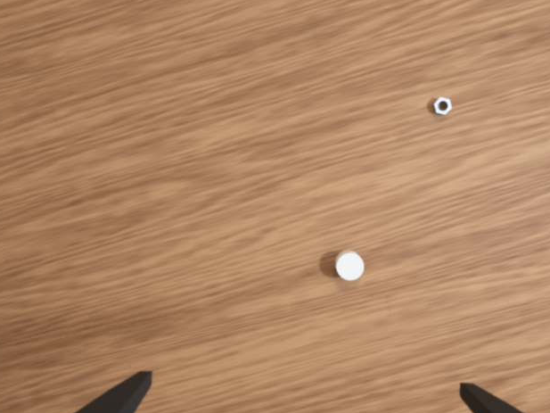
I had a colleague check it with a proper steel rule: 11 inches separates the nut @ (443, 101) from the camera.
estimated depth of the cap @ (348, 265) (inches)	11
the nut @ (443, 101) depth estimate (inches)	11
